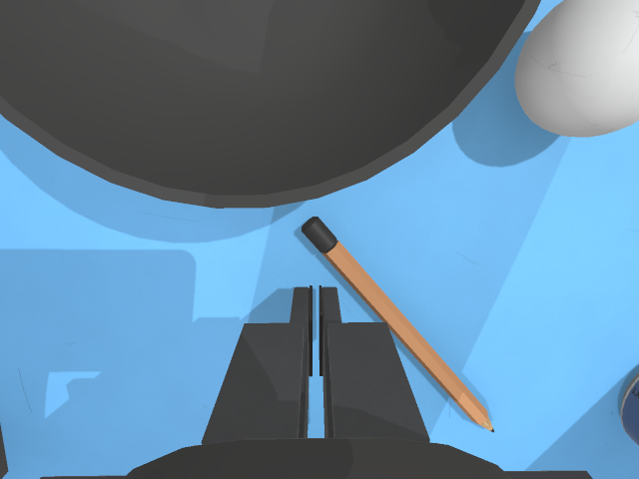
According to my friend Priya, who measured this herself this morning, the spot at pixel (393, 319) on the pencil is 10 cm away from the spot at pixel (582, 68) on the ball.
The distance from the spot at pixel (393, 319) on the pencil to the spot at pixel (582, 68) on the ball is 10 cm.
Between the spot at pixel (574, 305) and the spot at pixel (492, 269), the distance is 4 cm.
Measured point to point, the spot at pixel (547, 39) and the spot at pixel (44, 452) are 26 cm apart.
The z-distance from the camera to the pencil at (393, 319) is 14 cm.
